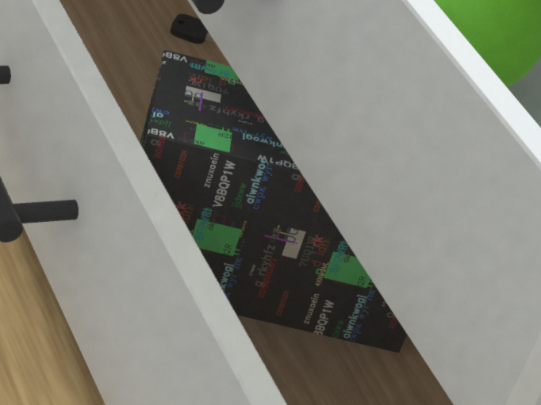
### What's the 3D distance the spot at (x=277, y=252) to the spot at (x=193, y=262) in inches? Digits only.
4.1

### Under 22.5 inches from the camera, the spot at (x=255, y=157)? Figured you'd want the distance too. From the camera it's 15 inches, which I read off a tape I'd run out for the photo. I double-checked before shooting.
yes

